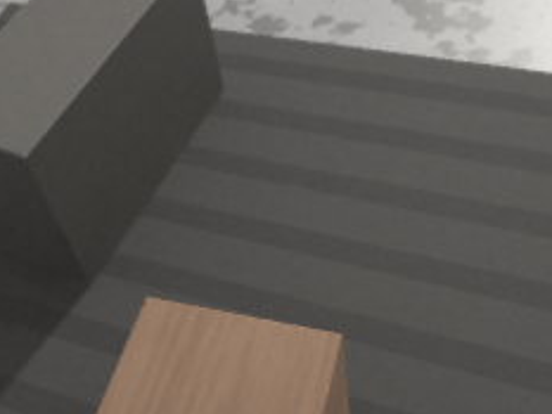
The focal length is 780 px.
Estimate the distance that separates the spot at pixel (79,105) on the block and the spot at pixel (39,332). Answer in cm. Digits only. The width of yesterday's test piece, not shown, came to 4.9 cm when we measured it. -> 6.3
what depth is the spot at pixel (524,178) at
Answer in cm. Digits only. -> 22.1
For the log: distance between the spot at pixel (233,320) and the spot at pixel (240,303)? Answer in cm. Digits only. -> 5.1
